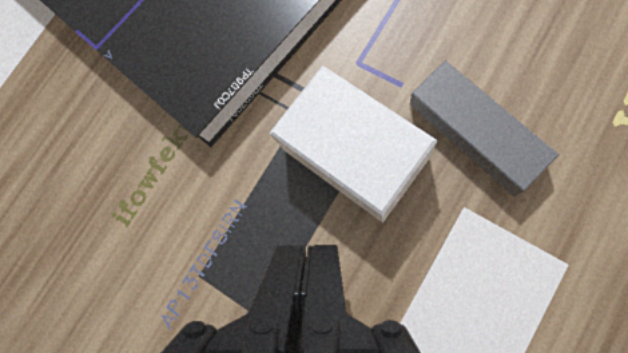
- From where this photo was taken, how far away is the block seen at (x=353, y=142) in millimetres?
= 148
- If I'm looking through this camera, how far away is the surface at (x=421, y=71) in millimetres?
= 177
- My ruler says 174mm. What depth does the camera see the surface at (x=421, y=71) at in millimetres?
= 174
